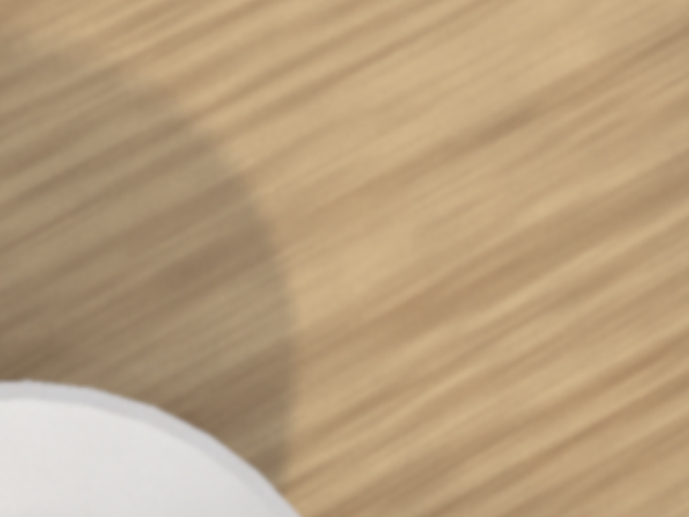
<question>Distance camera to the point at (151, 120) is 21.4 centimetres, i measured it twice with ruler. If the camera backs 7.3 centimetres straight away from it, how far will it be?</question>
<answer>28.7 centimetres</answer>
